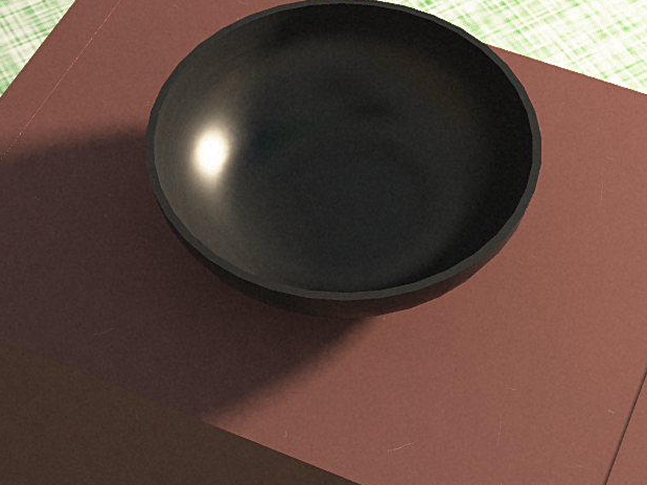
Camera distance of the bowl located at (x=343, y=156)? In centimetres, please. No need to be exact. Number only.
56
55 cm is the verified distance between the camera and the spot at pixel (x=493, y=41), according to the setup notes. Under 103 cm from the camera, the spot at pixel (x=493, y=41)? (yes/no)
yes
